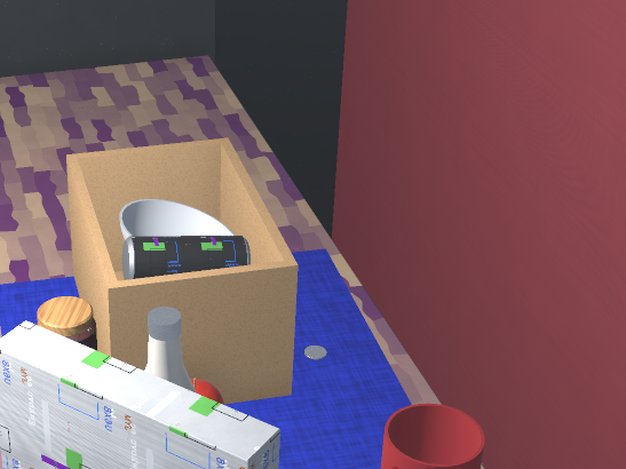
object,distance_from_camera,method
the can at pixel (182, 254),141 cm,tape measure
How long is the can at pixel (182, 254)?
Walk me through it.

Depth ~ 141.0 cm (given)
Edges: (122, 259), (248, 245)
Apparent span = sqrt((248 - 122)**2 + (259 - 245)**2) = 127 px
Focal length ~ 1310 px
Physical span = depth * apparent span / focal length = 141.0 * 127 / 1310 = 13.7 cm
